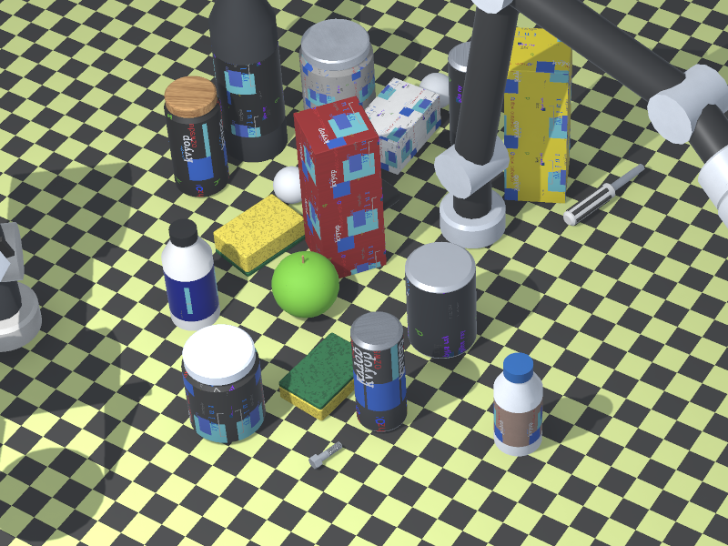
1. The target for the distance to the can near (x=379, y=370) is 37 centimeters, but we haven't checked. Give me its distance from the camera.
218 centimeters
